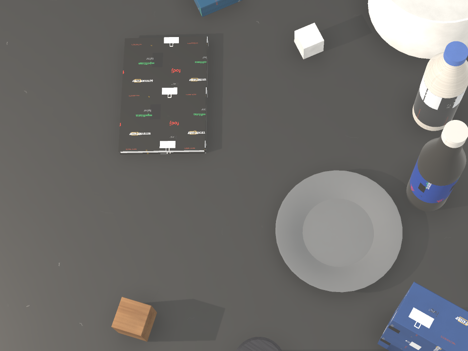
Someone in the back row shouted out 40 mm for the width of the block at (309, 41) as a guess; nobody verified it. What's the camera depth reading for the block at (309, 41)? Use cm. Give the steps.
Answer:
Physical size ≈ 4.1 cm
Edges: (296, 46), (321, 35)
Apparent size = √((321 - 296)² + (46 - 35)²) = 27 px
Focal length ≈ 840 px
Depth = focal length · physical size / apparent size = 840 · 4.1 / 27 = 127.6 cm
